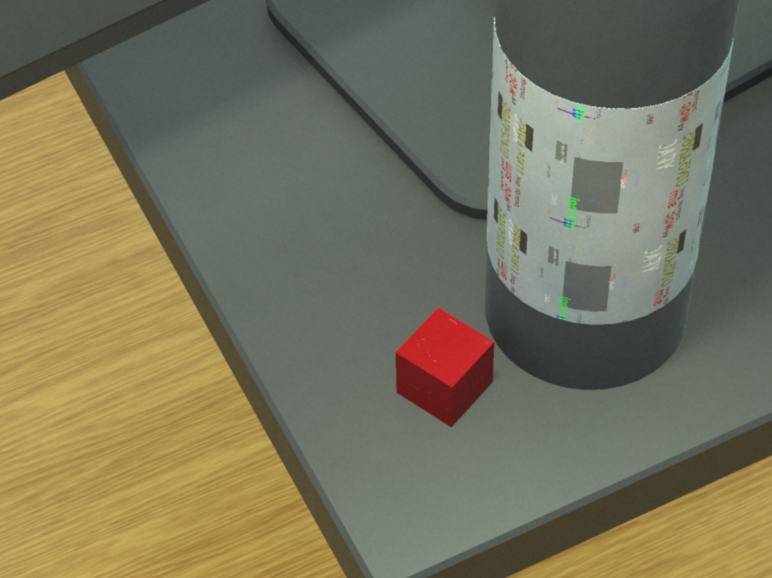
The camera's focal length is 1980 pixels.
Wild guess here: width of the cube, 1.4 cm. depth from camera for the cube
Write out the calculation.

True span ≈ 3.4 cm
Edges: (406, 342), (483, 391)
Span in pixels = √((483 - 406)² + (391 - 342)²) = 91 px
Depth = focal length × true span / span in pixels = 1980 × 3.4 / 91 = 74.0 cm
